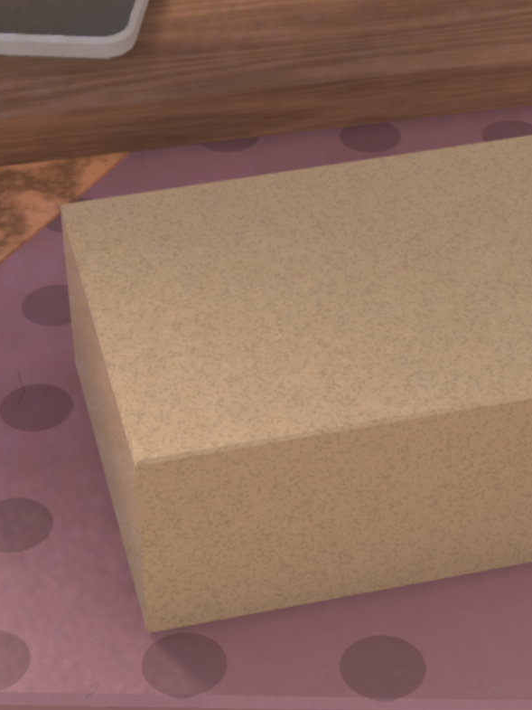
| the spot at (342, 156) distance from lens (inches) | 23.6 |
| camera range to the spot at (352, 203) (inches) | 19.1 |
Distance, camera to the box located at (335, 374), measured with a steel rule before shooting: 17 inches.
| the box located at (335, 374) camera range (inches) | 17 |
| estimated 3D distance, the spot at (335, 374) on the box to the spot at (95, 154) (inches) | 7.6 |
